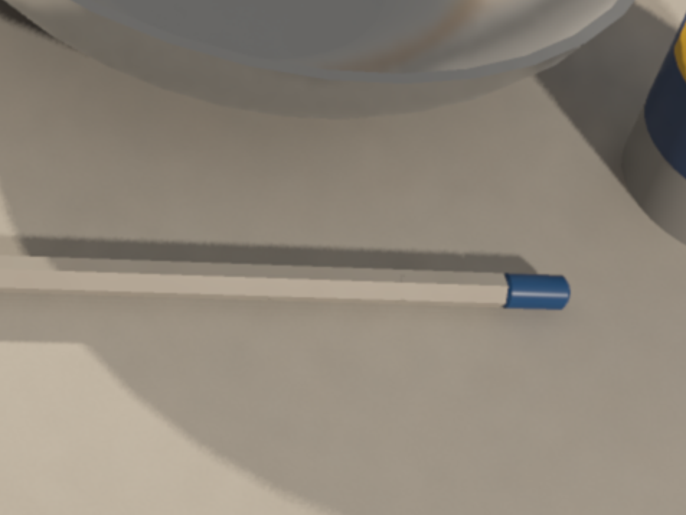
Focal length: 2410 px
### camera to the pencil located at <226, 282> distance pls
Approximately 473 millimetres.

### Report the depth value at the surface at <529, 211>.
523 millimetres from the camera.

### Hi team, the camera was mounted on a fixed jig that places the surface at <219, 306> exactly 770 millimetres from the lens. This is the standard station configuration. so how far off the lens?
I'll go with the given 770 millimetres.

